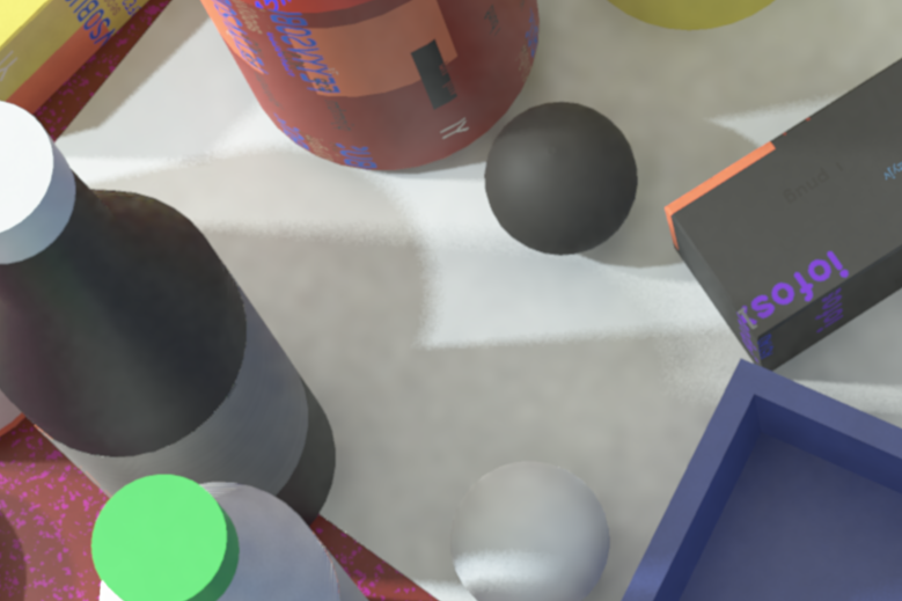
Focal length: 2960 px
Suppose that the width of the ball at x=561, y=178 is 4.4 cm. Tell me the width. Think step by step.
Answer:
Actual size ~ 4.4 cm (given)
So the width is 4.4 cm.
